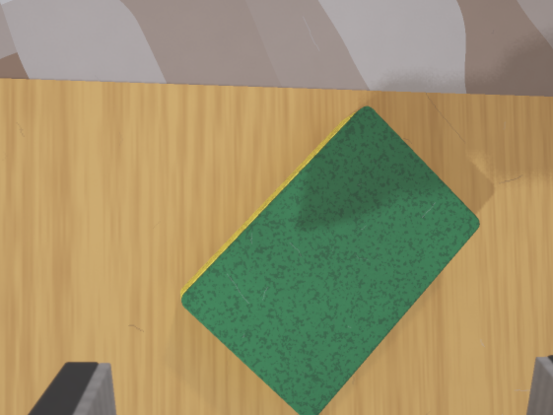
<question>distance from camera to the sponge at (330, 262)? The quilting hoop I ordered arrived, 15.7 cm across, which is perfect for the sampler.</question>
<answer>18.9 cm.</answer>
